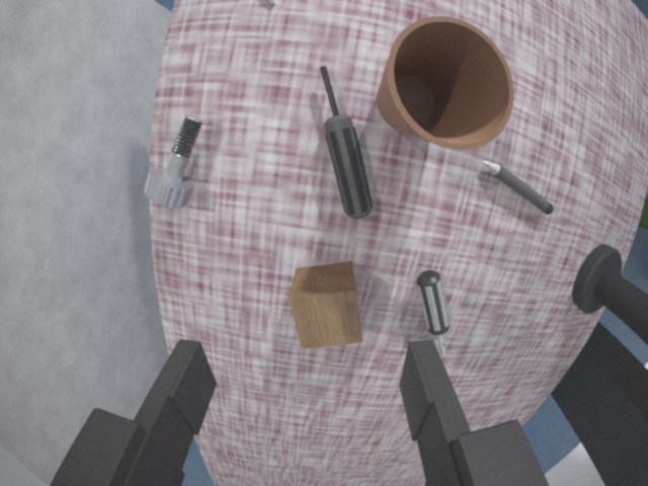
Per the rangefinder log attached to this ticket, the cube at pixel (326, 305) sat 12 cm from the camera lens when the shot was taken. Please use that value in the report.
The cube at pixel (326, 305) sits 12 cm from the camera.
